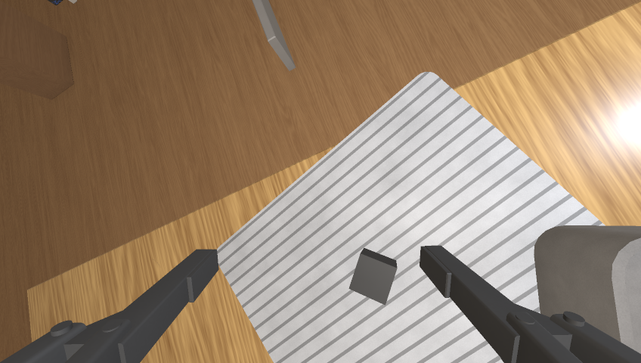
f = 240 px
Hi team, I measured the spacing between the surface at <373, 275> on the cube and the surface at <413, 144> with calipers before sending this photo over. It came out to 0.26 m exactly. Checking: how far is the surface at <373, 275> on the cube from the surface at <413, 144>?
The answer is 0.26 m.
